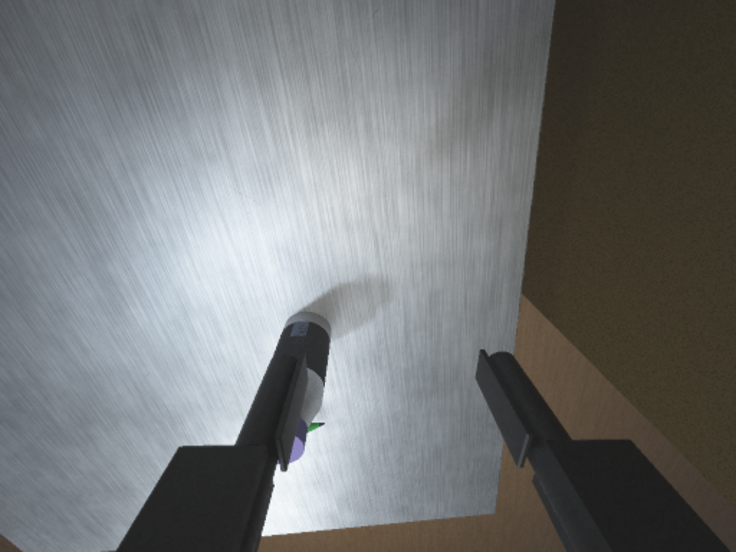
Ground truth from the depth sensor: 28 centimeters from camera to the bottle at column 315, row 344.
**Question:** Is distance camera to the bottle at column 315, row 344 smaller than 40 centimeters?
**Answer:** Yes

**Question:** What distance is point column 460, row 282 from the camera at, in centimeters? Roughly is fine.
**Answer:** The camera is 31 centimeters from point column 460, row 282.

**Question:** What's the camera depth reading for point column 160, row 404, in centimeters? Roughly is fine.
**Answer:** 37 centimeters from the camera.

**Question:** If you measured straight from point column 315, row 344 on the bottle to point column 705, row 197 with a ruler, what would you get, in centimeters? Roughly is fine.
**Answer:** It comes to 63 centimeters.

